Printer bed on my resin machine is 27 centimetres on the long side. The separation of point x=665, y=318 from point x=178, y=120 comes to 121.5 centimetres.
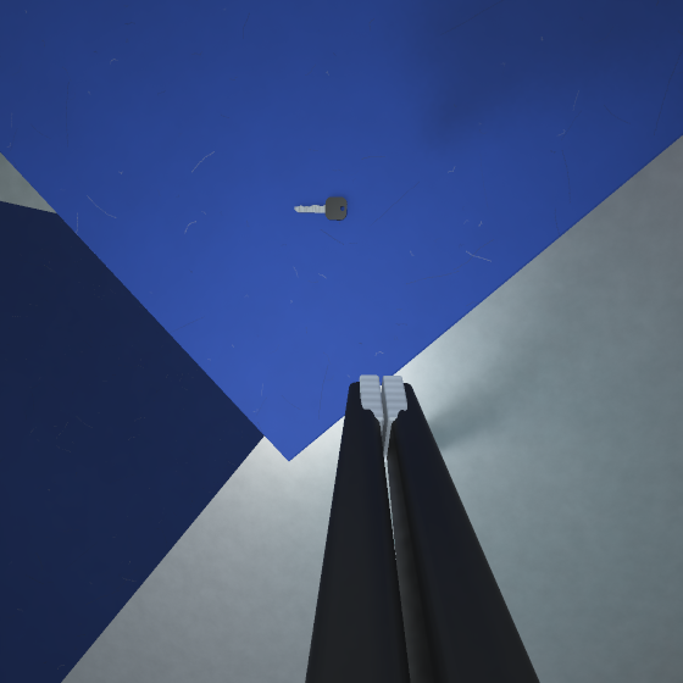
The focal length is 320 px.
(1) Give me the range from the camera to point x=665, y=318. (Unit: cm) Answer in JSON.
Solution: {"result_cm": 89.7}
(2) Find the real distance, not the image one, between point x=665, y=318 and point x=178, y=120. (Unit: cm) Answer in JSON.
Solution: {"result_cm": 121.5}
